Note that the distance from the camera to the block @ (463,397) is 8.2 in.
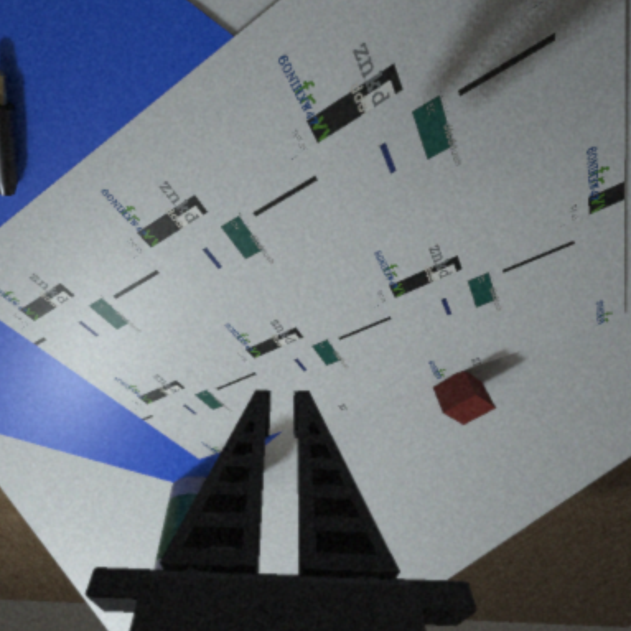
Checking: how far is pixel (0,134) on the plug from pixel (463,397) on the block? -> Straight line: 9 in.
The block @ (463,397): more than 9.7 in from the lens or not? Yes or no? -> no
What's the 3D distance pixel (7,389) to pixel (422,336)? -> It comes to 9.4 in.
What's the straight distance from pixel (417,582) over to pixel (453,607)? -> It comes to 0.3 in.
